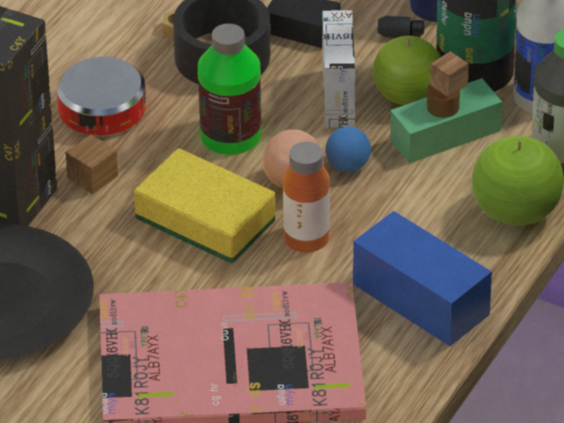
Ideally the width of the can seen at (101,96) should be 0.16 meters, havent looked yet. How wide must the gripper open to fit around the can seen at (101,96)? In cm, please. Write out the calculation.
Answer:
Depth ≈ 317.7 cm
Endpoints: (57, 99), (144, 94)
Apparent span = √((144 - 57)² + (99 - 94)²) = 87 px
Focal length ≈ 3340 px
True span = depth × apparent span / focal length = 317.7 × 87 / 3340 = 8.3 cm
